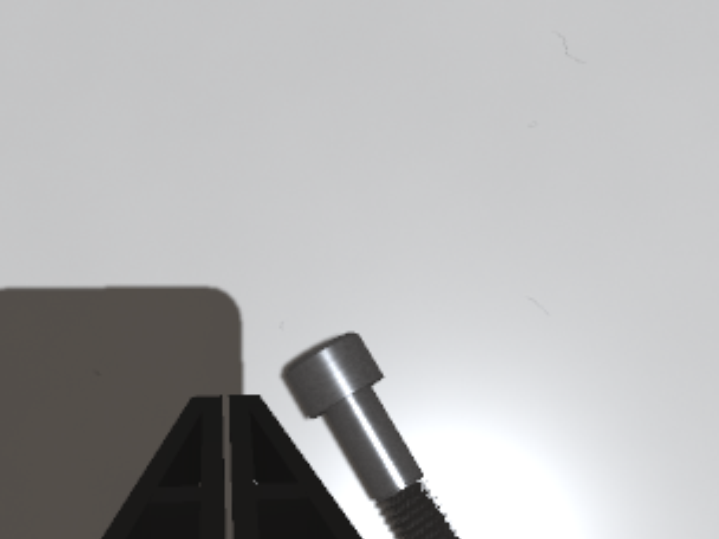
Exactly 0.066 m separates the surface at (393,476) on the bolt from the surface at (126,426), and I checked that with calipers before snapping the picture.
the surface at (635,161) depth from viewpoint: 0.274 m
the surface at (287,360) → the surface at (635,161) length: 0.101 m
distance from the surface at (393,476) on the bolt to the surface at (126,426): 0.066 m
